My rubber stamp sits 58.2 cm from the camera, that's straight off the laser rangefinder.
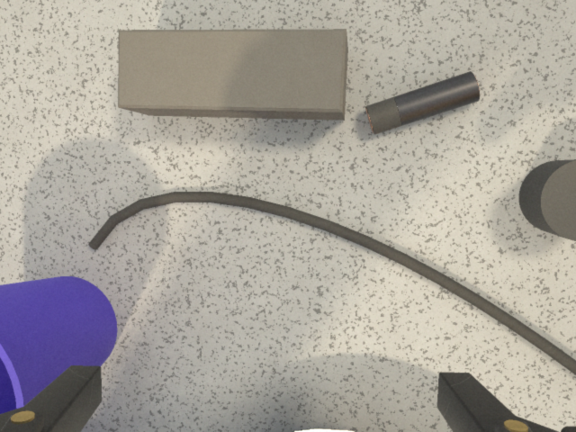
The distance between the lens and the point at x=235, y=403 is 28.2 cm.
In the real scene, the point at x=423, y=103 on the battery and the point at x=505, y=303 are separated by 10.5 cm, point to point.
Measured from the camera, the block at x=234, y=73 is 22.6 cm away.
